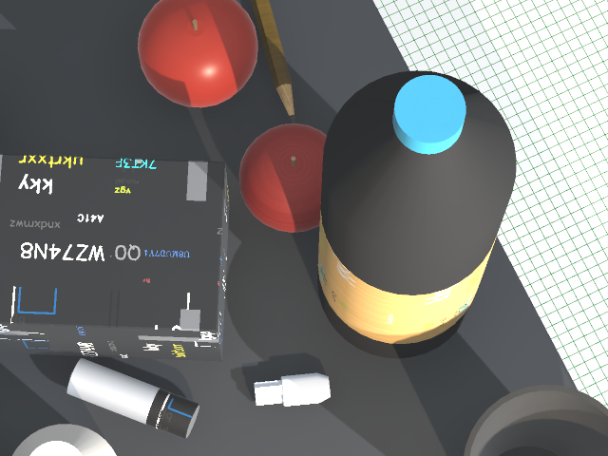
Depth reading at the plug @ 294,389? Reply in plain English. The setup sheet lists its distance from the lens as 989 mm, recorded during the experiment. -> The range from the camera to the plug @ 294,389 is 989 mm.
